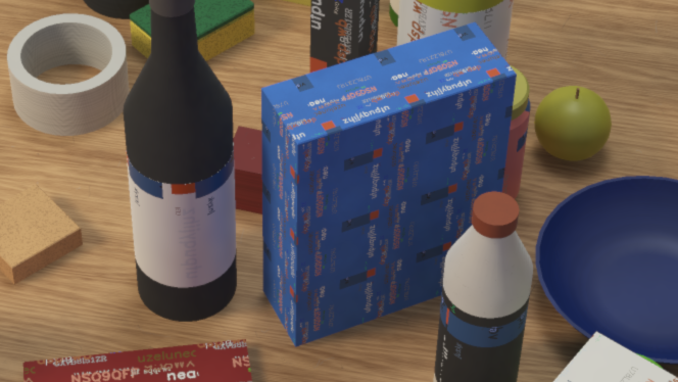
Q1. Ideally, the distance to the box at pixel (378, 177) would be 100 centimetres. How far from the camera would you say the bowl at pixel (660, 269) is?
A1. 143 centimetres.

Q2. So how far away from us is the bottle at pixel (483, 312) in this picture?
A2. 124 centimetres.

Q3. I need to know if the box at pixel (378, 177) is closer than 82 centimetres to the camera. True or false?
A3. False.

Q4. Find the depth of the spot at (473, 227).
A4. 123 centimetres.

